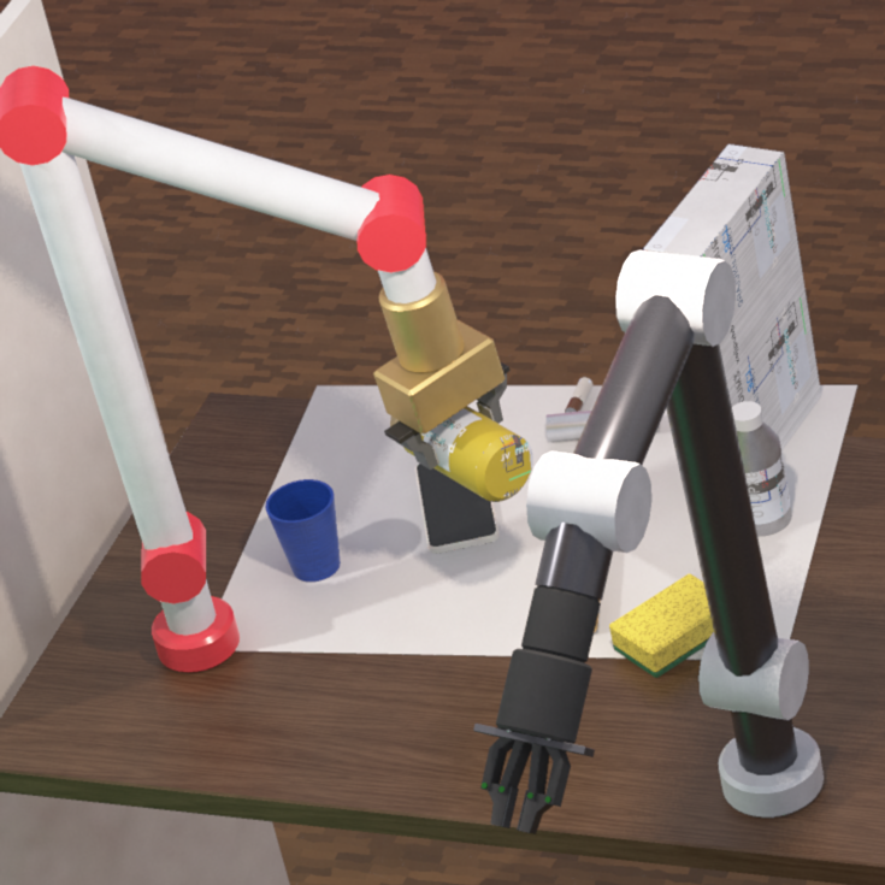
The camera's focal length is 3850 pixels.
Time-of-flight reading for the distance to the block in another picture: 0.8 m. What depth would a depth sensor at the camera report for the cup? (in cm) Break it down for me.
Real size: about 9.7 cm
Edges: (291, 481), (331, 574)
Apparent size = sqrt((331 - 291)^2 + (574 - 481)^2) = 101 px
Distance = focal length * real size / apparent size = 3850 * 9.7 / 101 = 369.8 cm
